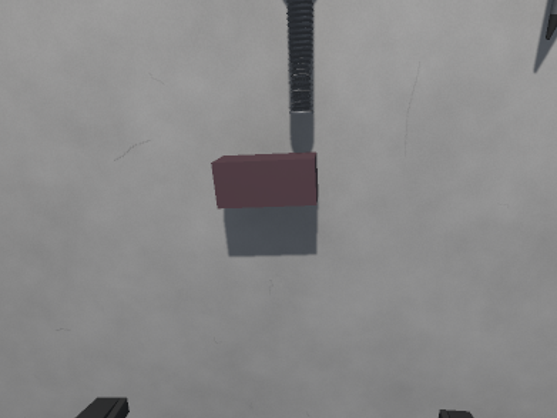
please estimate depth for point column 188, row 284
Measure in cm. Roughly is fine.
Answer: 24
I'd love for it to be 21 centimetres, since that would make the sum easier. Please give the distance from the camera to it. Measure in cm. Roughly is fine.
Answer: 24
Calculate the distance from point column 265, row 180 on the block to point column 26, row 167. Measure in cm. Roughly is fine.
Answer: 13
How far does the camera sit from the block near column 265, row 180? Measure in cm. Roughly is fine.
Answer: 19
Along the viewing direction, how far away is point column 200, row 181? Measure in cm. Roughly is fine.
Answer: 22
